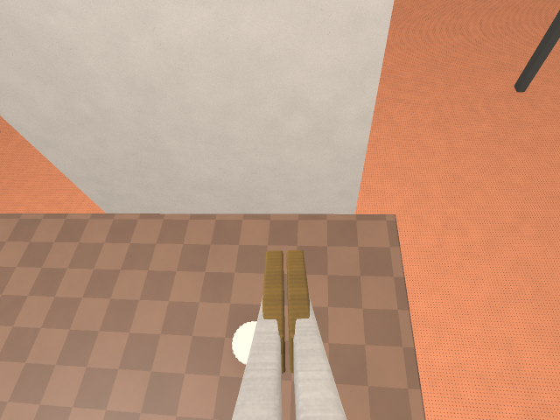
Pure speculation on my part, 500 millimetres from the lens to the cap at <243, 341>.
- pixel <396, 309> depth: 389 millimetres
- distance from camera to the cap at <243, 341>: 374 millimetres
